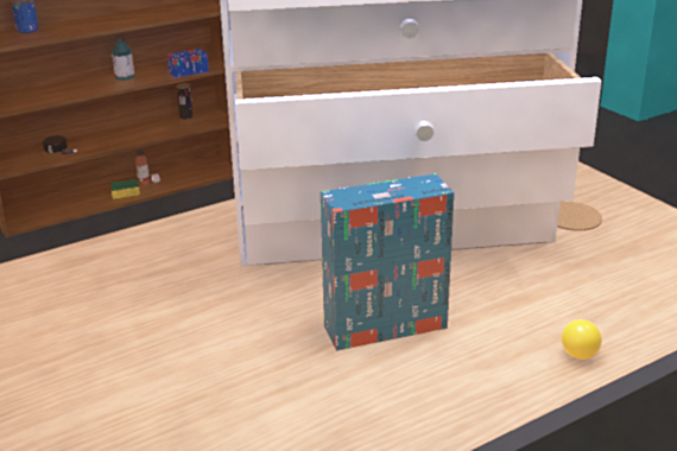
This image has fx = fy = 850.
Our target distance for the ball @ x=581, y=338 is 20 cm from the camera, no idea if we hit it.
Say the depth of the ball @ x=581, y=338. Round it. 112 cm
